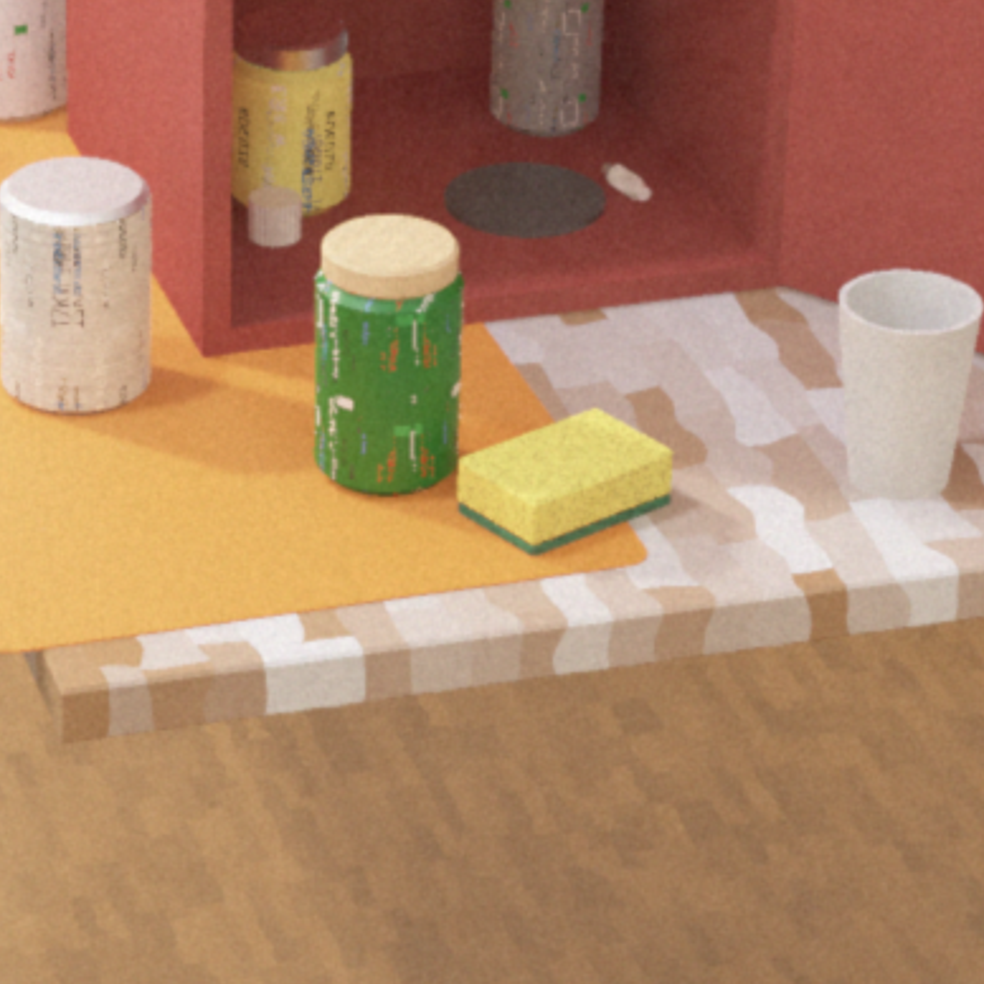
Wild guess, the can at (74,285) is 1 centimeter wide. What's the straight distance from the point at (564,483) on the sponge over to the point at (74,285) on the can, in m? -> Approximately 0.27 meters
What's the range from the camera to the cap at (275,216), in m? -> Approximately 2.63 meters
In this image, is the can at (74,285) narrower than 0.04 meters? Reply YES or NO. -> NO
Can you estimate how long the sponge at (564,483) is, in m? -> Approximately 0.1 meters
